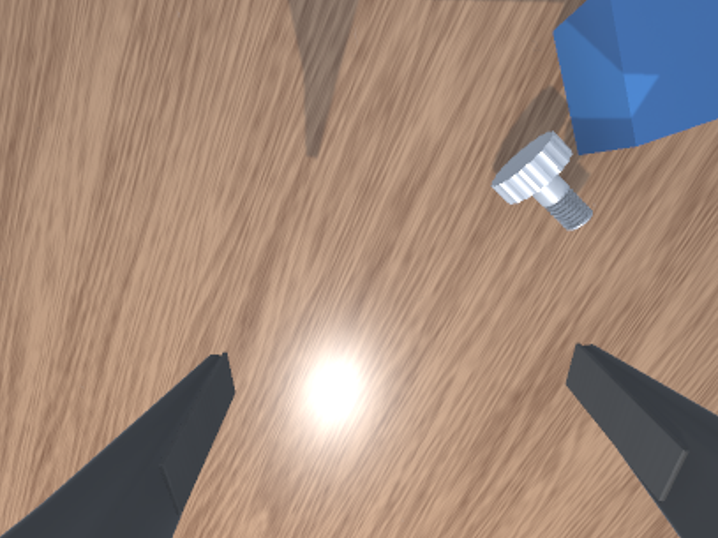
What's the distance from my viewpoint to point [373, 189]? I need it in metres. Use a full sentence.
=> The range from the camera to point [373, 189] is 0.156 metres.
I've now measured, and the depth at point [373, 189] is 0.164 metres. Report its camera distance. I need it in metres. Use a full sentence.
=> The range from the camera to point [373, 189] is 0.164 metres.
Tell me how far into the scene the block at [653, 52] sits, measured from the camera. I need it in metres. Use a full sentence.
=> Measured from the camera, the block at [653, 52] is 0.112 metres away.
